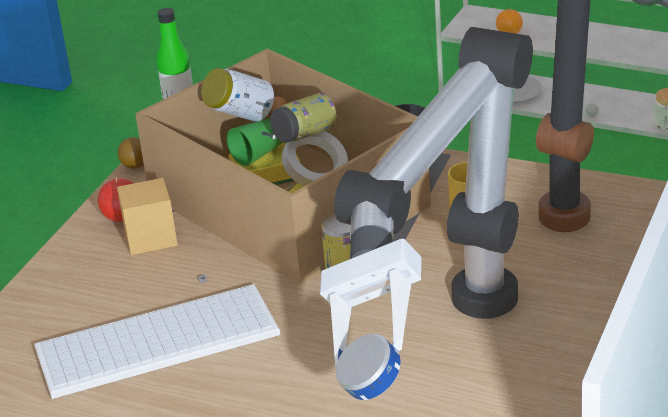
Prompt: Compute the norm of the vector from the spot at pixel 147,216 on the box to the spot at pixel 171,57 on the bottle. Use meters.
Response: 0.41 meters

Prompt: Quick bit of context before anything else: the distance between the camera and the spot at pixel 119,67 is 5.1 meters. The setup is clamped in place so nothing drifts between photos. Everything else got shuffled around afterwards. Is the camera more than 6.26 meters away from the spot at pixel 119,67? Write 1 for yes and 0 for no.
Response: 0

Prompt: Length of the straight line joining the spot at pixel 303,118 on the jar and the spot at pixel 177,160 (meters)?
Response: 0.23 meters

